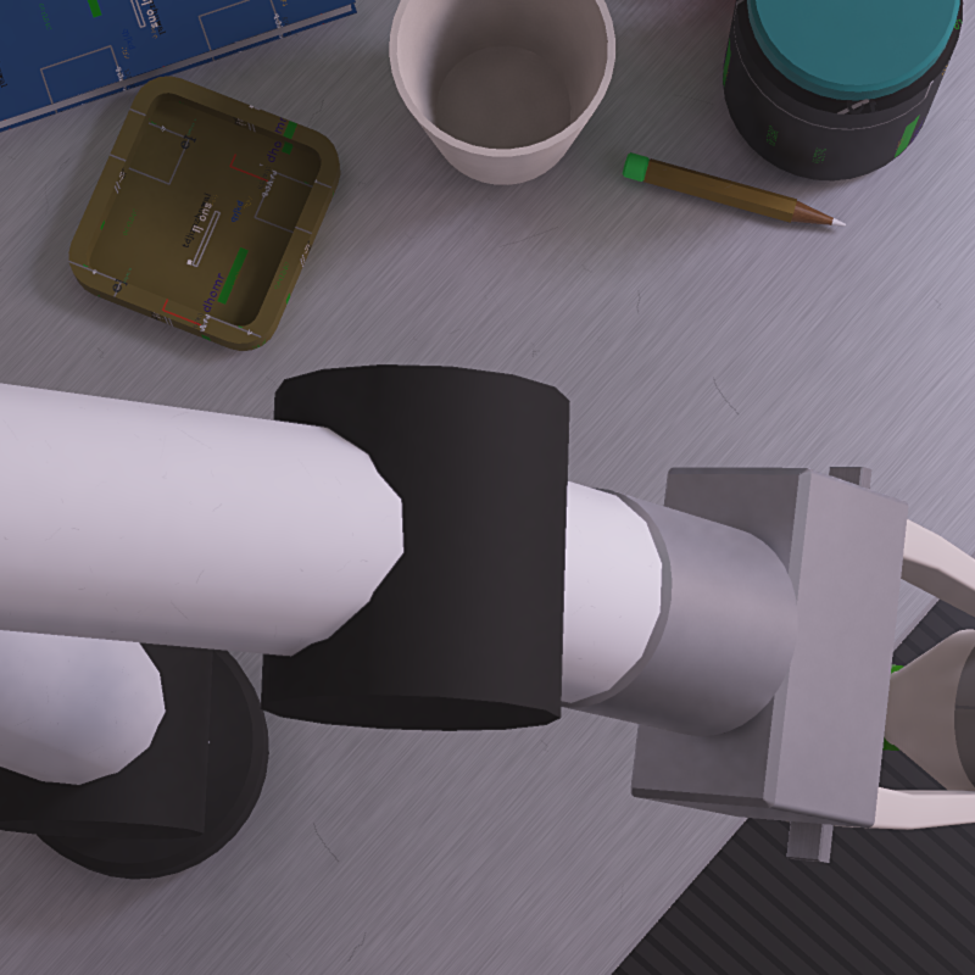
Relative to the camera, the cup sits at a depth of 1.4 metres.
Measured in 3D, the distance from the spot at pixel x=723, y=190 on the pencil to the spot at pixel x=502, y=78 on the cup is 0.1 metres.
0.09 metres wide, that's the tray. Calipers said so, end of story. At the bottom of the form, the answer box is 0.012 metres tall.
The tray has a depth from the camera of 1.36 metres.
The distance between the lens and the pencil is 1.36 metres.
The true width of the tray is 0.09 metres.
